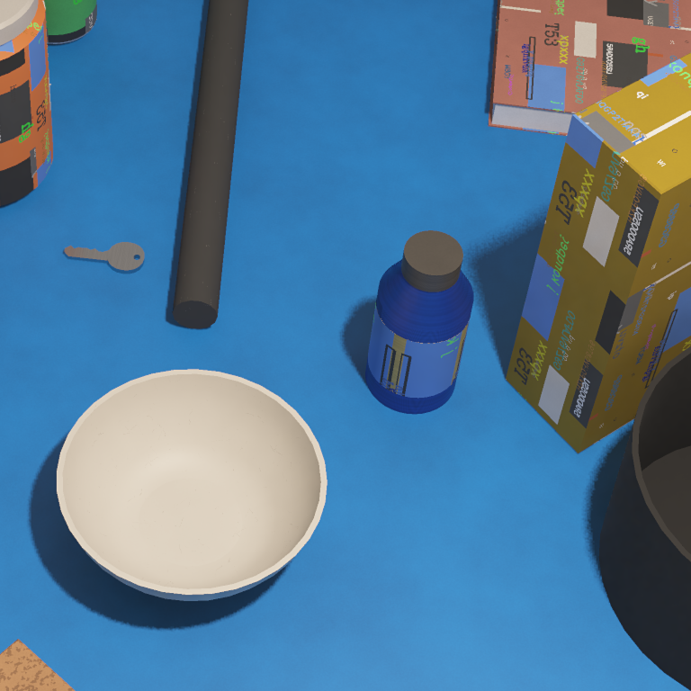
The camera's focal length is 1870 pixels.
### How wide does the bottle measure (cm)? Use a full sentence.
Width-wise, the bottle comes in at 4.8 cm.

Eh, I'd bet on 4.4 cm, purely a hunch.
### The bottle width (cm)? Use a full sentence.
In reality, the bottle is 4.8 cm wide.

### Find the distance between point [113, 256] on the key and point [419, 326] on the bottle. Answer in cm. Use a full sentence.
The straight-line distance between point [113, 256] on the key and point [419, 326] on the bottle is 20.3 cm.

